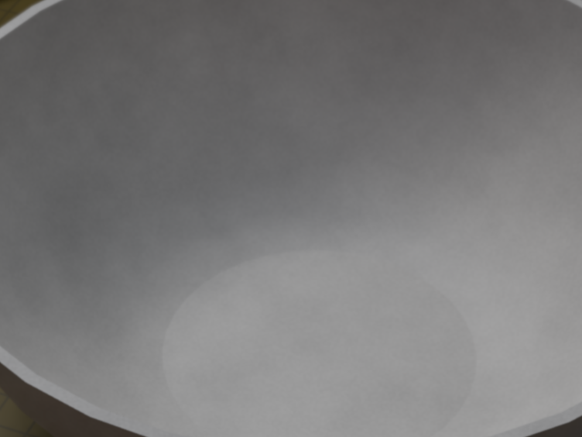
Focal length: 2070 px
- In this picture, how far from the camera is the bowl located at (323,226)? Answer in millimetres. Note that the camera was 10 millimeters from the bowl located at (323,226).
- I think there's been a mix-up: it looks like 553 millimeters, not 10 millimeters.
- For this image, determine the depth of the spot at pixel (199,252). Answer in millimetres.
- That's 544 millimeters.
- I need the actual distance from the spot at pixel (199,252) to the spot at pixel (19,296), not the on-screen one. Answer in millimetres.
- Approximately 60 millimeters.
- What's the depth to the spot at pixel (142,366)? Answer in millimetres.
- I'd estimate 512 millimeters.
